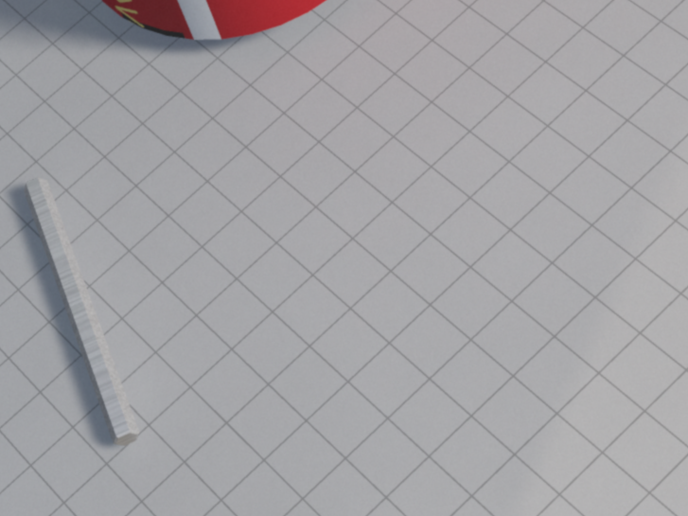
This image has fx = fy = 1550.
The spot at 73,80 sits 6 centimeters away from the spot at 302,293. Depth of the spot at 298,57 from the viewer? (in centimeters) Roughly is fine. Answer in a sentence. The spot at 298,57 sits 26 centimeters from the camera.
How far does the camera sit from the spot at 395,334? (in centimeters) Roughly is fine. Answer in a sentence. Seen from the camera, the spot at 395,334 lies at a depth of 23 centimeters.
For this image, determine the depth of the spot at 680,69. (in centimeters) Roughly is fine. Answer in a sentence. The camera is separated from the spot at 680,69 by 24 centimeters.
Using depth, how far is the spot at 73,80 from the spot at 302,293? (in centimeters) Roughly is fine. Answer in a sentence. Going straight from the spot at 73,80 to the spot at 302,293 covers 6 centimeters.
